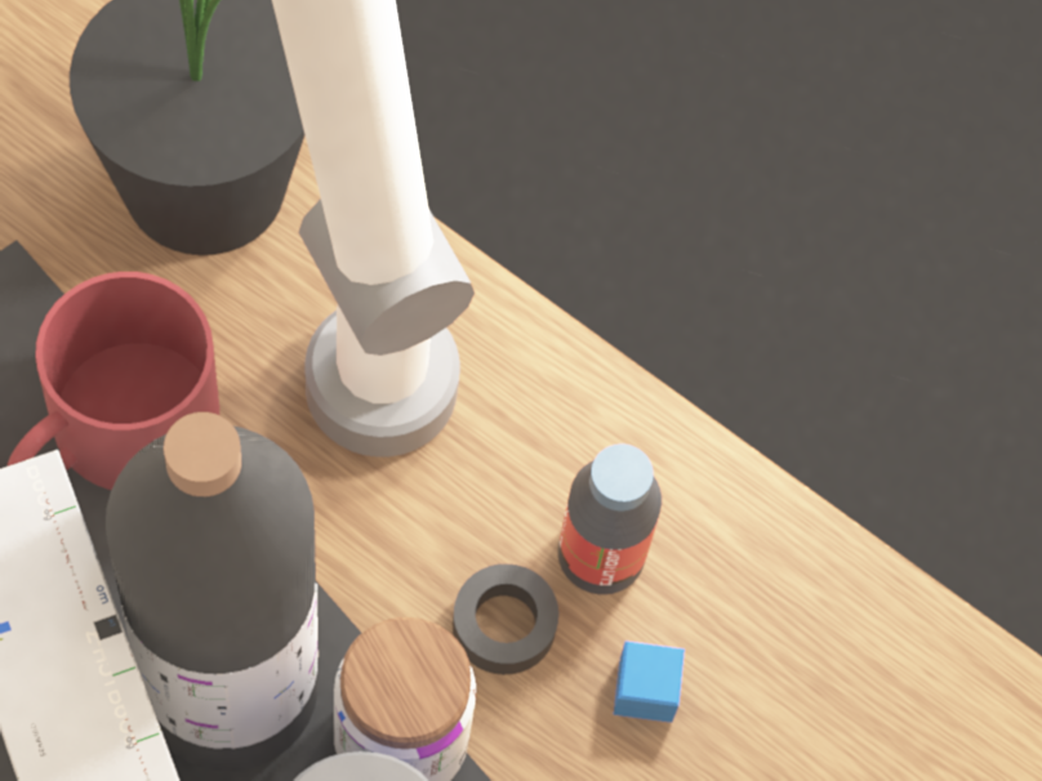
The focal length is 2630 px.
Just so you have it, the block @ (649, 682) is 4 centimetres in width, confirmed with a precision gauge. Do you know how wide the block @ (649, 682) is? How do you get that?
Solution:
Real span ~ 4.0 cm, as given
So the width is 4.0 cm.
